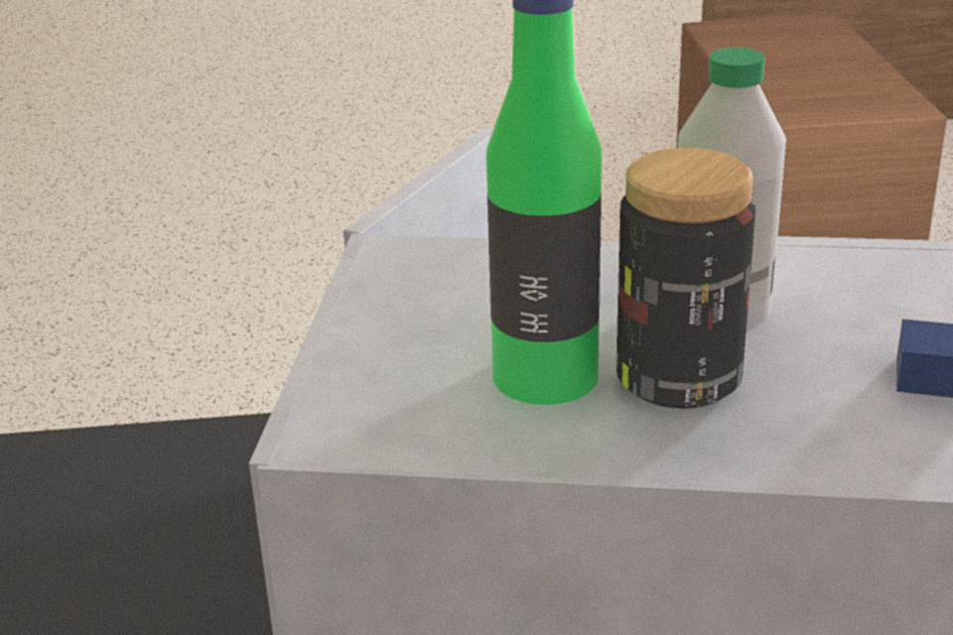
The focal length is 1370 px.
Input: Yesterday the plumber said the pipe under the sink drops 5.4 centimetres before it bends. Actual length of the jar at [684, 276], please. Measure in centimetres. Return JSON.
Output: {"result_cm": 13.8}
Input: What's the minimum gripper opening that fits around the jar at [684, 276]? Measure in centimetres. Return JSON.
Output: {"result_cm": 6.8}
